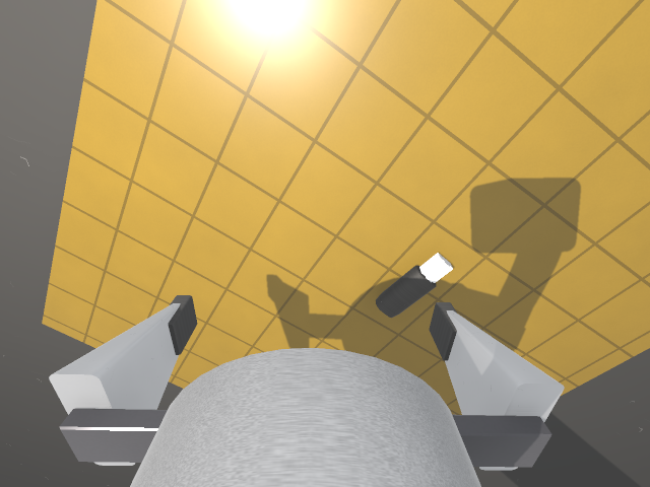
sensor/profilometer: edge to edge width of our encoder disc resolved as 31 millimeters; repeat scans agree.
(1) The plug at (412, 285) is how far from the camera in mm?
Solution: It's about 186 millimeters away.
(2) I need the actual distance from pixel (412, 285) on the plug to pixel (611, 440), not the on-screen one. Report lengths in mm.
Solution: 254 millimeters
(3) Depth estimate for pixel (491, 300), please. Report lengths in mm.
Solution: Depth: 200 millimeters.
